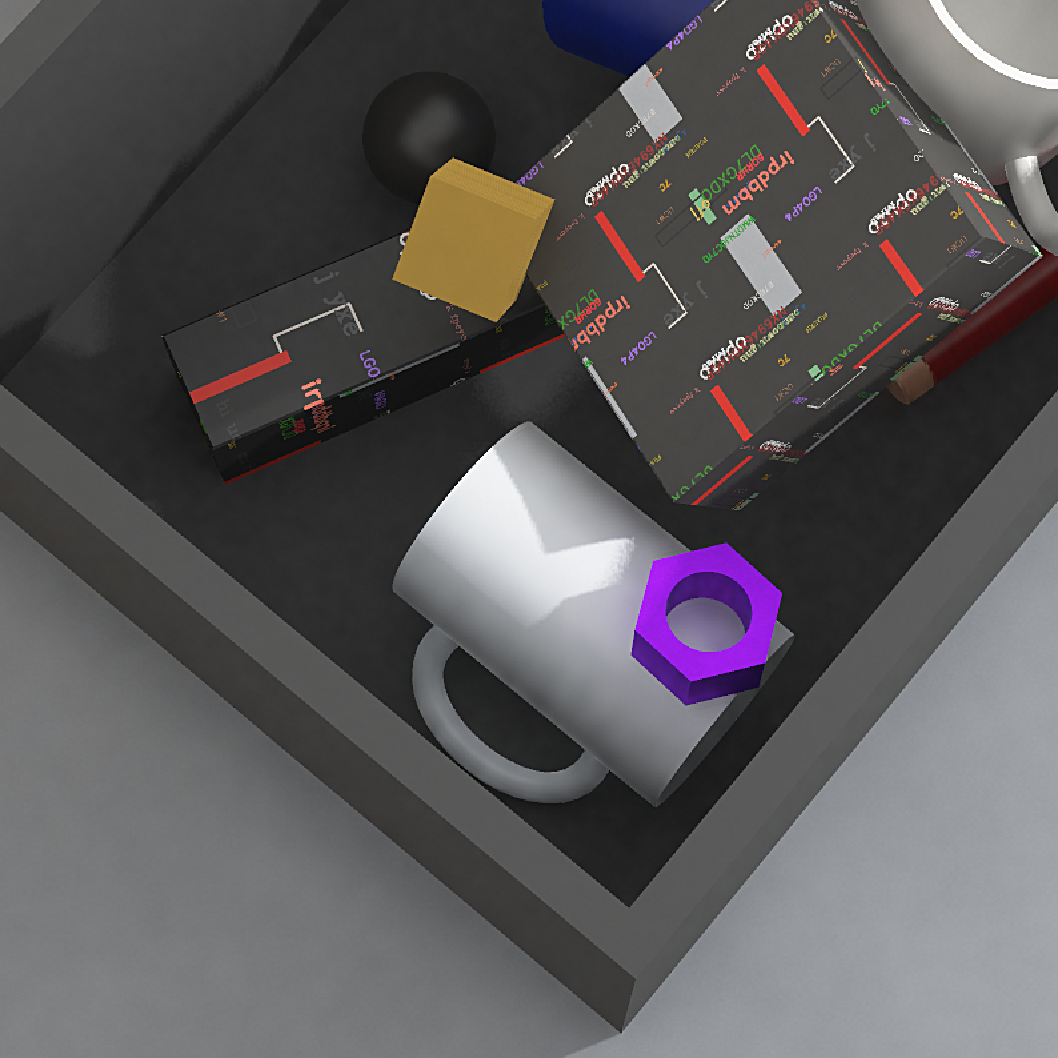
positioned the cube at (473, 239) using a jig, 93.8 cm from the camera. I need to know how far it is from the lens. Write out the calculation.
Depth: about 93.8 cm (as stated)
There's nothing to calculate: the depth is 93.8 cm.
